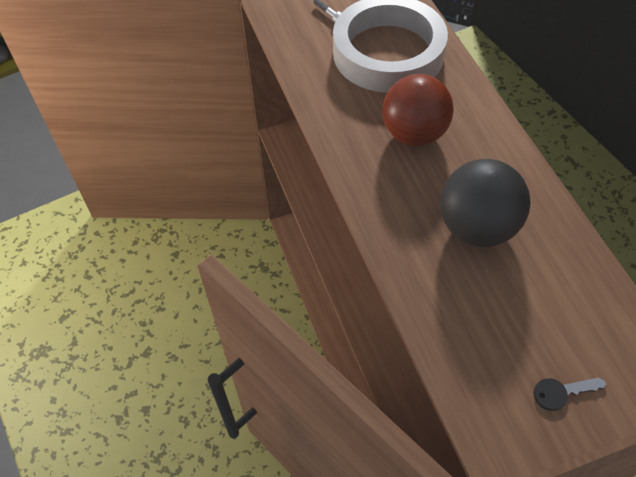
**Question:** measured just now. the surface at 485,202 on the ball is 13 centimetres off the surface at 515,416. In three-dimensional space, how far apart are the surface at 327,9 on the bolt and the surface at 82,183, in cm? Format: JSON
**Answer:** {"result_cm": 41.1}

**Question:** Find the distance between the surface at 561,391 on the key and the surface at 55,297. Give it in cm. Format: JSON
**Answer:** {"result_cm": 64.2}

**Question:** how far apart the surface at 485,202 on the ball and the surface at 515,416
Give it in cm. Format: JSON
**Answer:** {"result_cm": 13}

